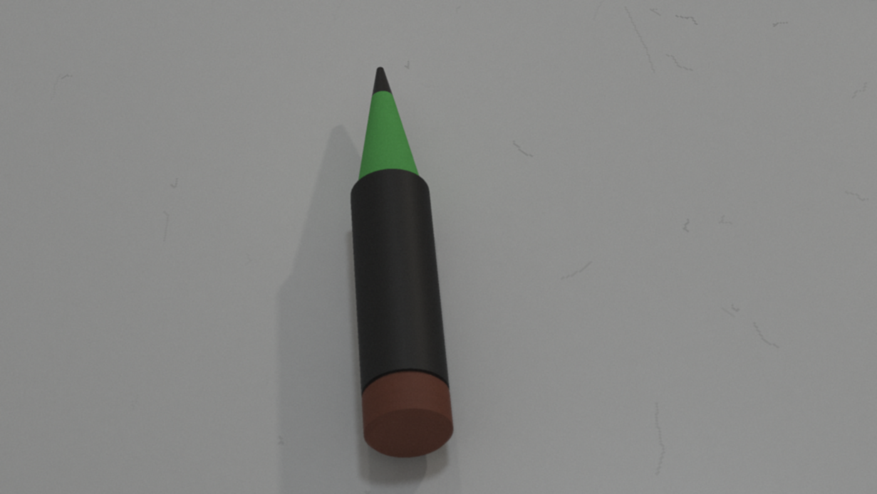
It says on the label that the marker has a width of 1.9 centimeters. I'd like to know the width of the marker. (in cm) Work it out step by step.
Real size ≈ 1.9 cm (as stated)
There's nothing to calculate: the width is 1.9 cm.
